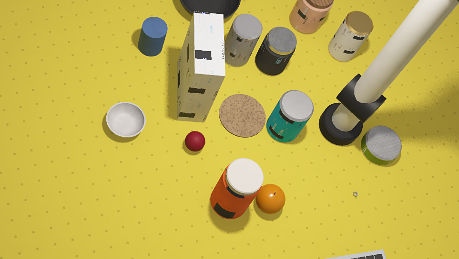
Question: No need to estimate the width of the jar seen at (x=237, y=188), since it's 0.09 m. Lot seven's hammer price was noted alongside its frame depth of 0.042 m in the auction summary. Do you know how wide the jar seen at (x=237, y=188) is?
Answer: 0.09 m.

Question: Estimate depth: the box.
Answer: About 1.73 m.

